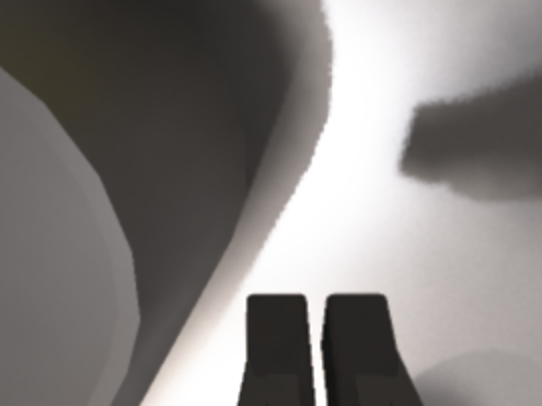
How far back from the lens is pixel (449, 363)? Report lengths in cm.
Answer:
12.9 cm
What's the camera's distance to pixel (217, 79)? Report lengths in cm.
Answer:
11.8 cm
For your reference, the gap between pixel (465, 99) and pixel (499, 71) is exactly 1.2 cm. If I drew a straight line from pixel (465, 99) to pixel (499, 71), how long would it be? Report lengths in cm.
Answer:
1.2 cm
